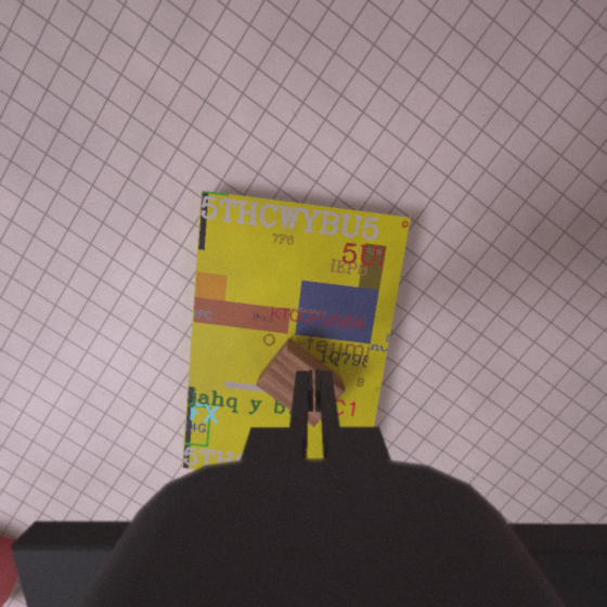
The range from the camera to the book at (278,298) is 188 millimetres.
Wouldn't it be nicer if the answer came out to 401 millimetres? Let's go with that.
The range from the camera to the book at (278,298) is 188 millimetres.
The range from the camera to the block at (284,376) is 174 millimetres.
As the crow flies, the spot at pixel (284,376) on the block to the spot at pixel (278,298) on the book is 48 millimetres.
